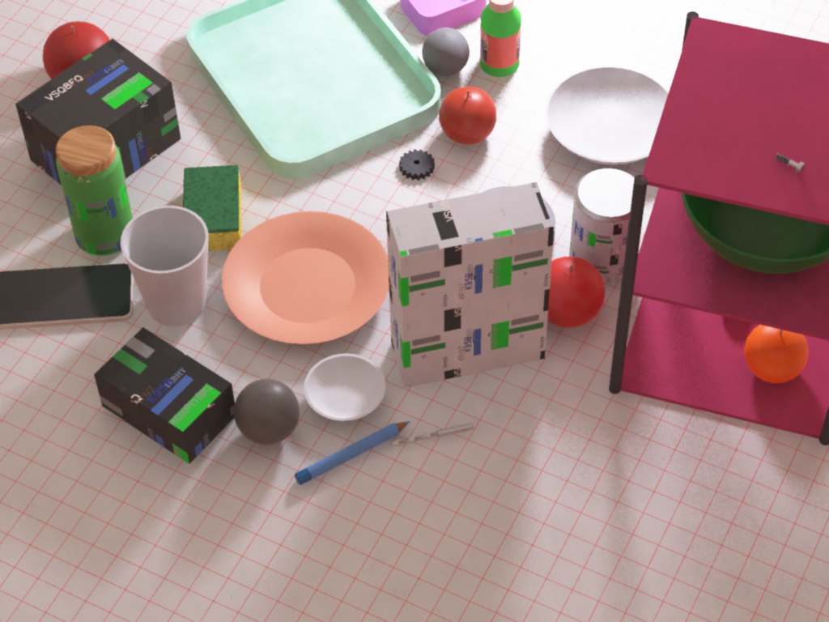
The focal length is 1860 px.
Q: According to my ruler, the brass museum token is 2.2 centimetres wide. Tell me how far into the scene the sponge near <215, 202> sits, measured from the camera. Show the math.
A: Actual span ≈ 6.2 cm
Opposite edges: (184, 208), (240, 208)
Span in the image = 240 − 184 = 56 px
Depth = focal length × actual span / span in the image = 1860 × 6.2 / 56 = 205.9 cm
